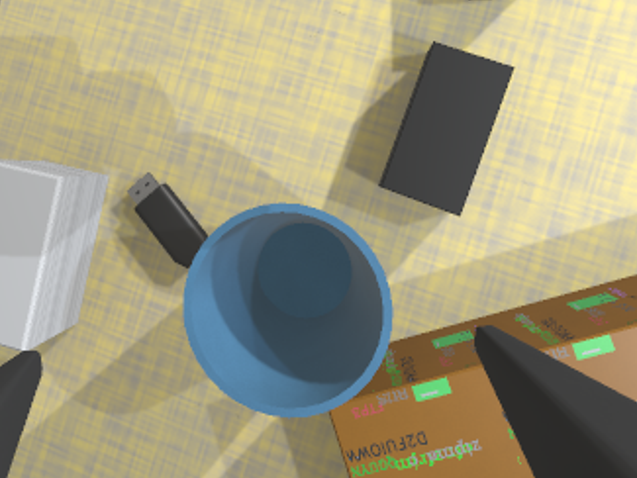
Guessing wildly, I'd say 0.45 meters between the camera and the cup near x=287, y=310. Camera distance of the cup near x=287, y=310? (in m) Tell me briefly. That's 0.298 meters.
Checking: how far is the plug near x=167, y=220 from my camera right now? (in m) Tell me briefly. Approximately 0.29 meters.
